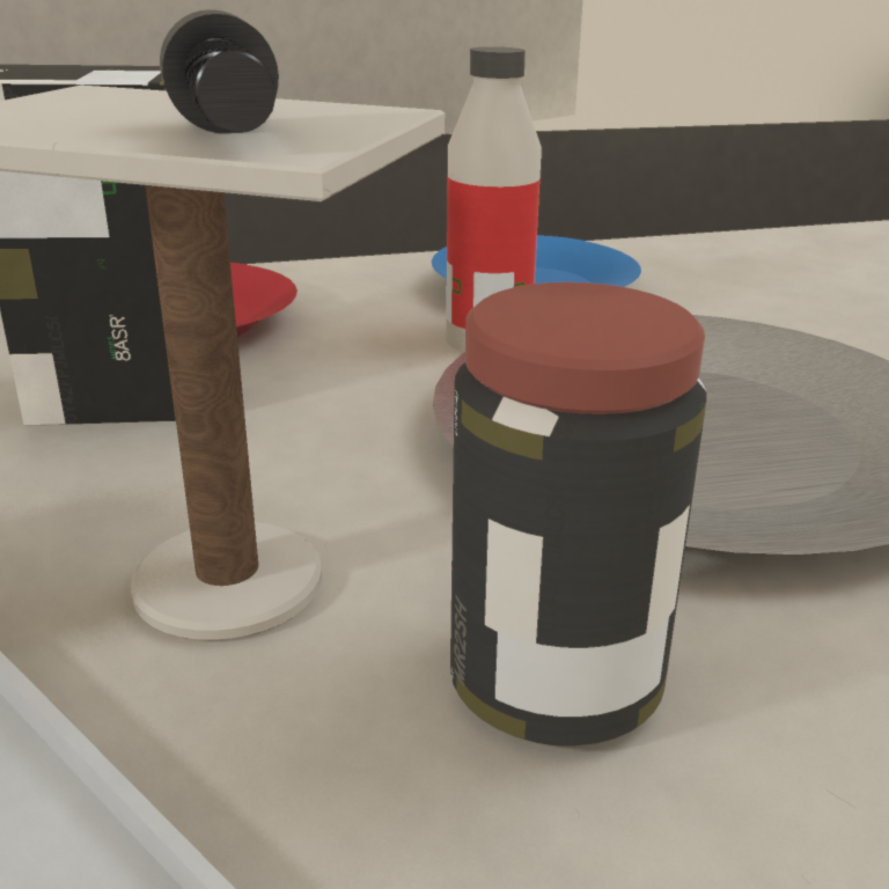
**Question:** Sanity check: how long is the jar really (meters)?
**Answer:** Approx. 0.138 m

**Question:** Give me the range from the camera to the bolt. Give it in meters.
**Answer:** Approx. 0.237 m

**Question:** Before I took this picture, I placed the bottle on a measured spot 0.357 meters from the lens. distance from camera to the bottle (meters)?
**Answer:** 0.357 m

